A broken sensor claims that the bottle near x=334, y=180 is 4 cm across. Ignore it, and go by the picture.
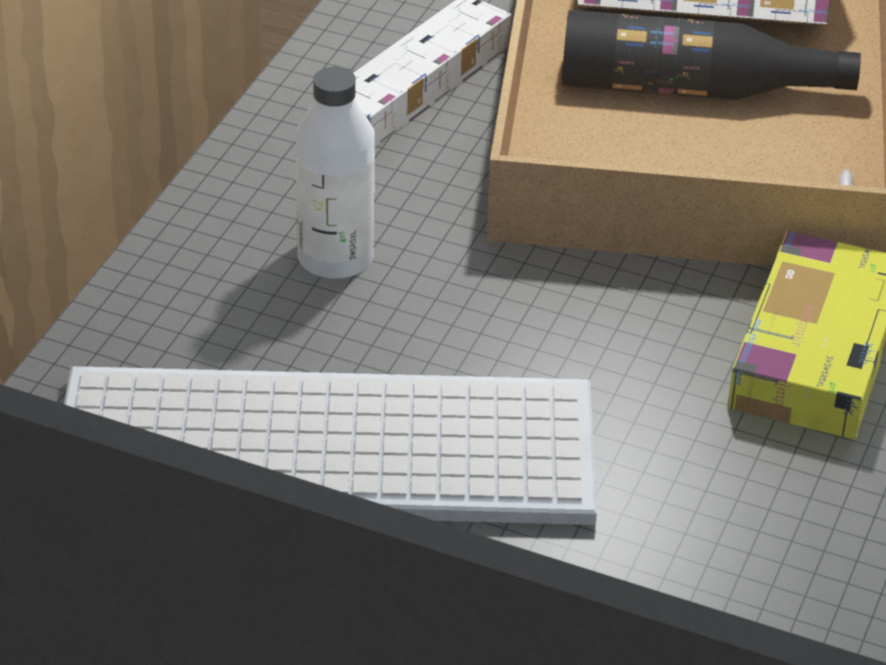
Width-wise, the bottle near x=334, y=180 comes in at 5 cm.
